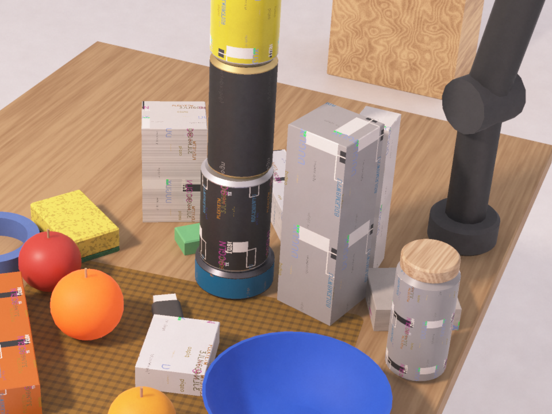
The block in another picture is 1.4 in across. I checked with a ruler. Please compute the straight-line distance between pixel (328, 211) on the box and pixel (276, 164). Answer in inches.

Roughly 10.7 in in a straight line.

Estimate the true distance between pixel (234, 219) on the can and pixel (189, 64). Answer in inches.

Approximately 23.5 in.

